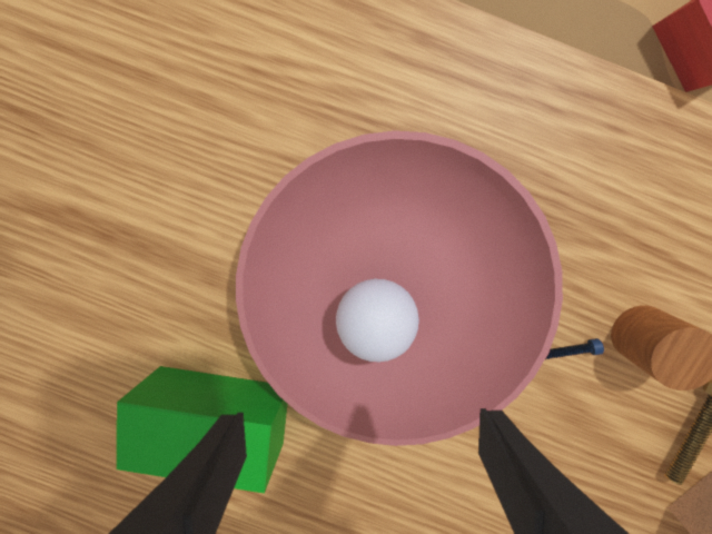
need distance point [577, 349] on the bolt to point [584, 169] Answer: 85 mm
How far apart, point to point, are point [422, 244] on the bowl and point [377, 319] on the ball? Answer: 48 mm
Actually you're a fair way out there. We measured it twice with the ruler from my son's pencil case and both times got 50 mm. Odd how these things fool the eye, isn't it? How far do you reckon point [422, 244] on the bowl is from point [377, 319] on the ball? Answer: 50 mm
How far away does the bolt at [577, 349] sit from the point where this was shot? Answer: 206 mm
